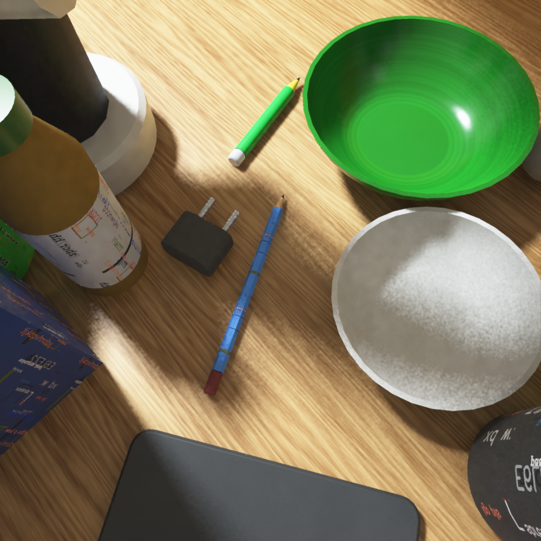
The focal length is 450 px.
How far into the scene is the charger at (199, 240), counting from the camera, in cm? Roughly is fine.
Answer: The range from the camera to the charger at (199, 240) is 27 cm.
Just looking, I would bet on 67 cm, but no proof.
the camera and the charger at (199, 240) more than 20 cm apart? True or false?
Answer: true
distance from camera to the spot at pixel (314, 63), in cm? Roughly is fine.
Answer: The spot at pixel (314, 63) sits 30 cm from the camera.
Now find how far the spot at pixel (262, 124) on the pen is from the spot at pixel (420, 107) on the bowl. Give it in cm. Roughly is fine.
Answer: The 3D distance between the spot at pixel (420, 107) on the bowl and the spot at pixel (262, 124) on the pen comes to 12 cm.
